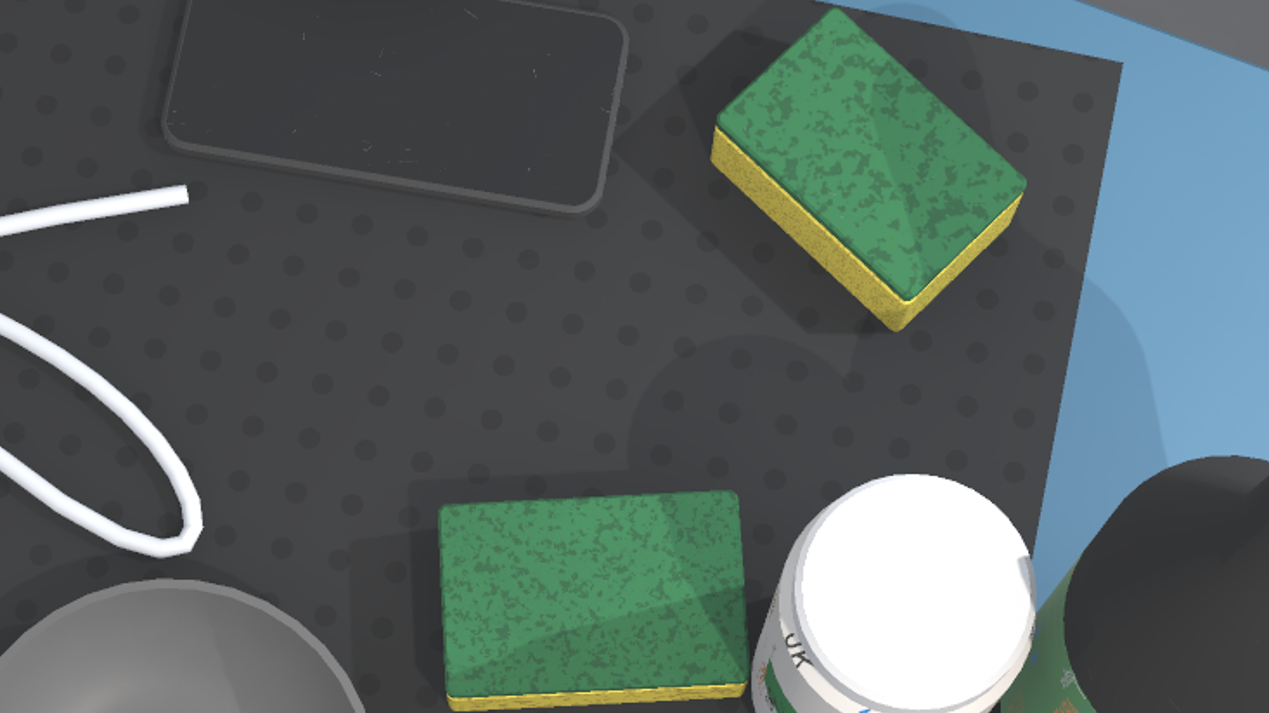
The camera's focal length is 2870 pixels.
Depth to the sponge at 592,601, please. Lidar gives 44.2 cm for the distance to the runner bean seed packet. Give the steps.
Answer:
True size ≈ 9.5 cm
Opposite edges: (441, 608), (744, 593)
Size in the image = √((744 − 441)² + (608 − 593)²) = 303 px
Distance = focal length × true size ÷ size in the image = 2870 × 9.5 ÷ 303 = 90.0 cm
